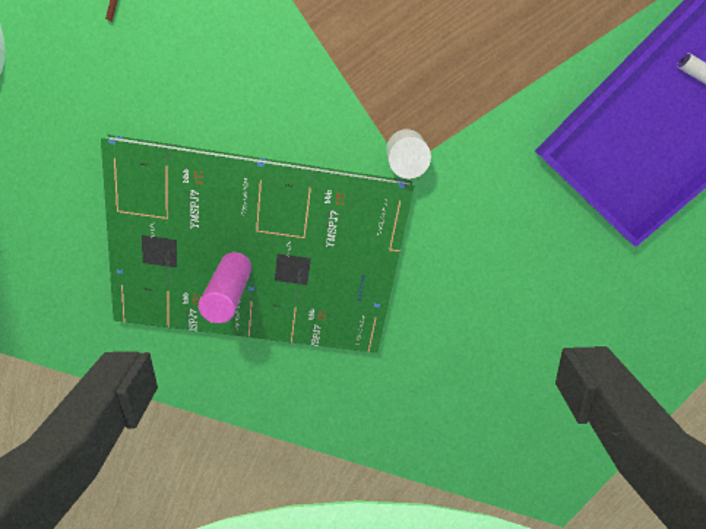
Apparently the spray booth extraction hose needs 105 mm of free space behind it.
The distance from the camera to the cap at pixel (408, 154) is 343 mm.
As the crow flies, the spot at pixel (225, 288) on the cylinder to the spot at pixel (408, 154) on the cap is 159 mm.
